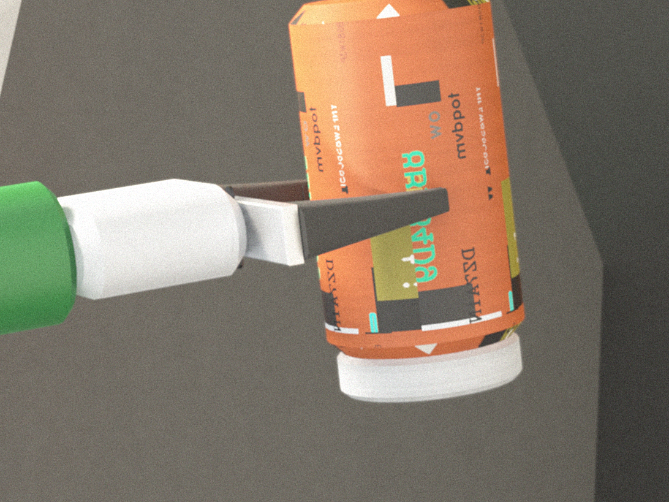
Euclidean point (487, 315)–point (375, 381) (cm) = 4
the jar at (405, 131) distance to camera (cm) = 86
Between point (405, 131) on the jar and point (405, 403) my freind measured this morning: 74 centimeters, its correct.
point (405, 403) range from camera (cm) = 165
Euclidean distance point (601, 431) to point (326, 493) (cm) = 77
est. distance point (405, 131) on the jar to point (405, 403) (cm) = 74
